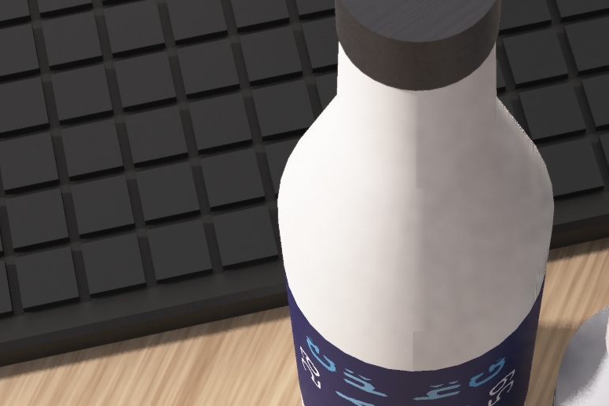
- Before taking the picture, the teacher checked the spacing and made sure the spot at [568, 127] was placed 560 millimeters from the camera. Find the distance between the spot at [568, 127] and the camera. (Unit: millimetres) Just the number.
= 560
